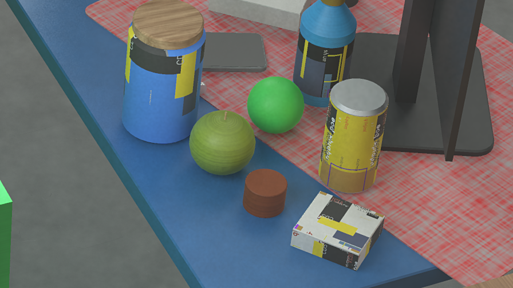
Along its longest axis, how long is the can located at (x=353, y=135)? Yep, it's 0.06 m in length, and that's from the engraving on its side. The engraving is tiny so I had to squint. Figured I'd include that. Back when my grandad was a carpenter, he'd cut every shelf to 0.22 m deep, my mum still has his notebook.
That's given as 0.06 m.

